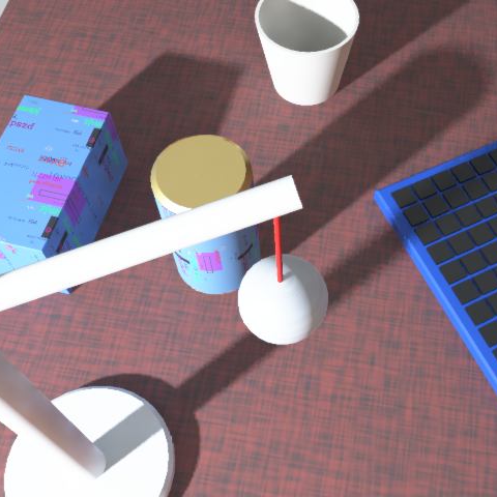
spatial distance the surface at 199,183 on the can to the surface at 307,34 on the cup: 26 cm
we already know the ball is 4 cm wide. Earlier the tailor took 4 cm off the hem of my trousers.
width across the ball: 4 cm
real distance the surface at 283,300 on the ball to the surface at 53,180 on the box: 27 cm
